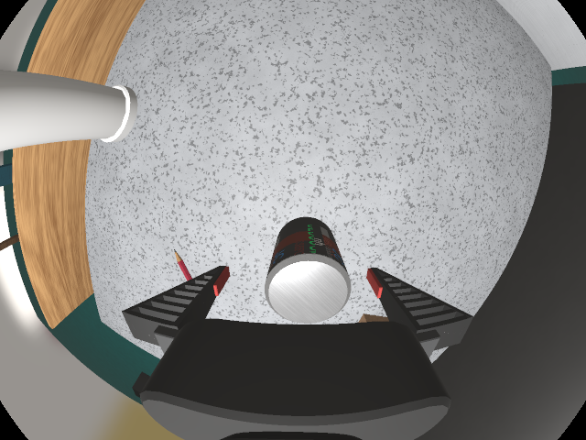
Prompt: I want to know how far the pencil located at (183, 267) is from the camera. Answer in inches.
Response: 11.2

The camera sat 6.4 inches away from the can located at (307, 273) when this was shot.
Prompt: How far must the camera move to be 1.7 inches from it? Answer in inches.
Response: 4.7

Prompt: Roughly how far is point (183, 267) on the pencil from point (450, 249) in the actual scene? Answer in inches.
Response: 16.2

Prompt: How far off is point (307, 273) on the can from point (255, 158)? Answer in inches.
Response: 6

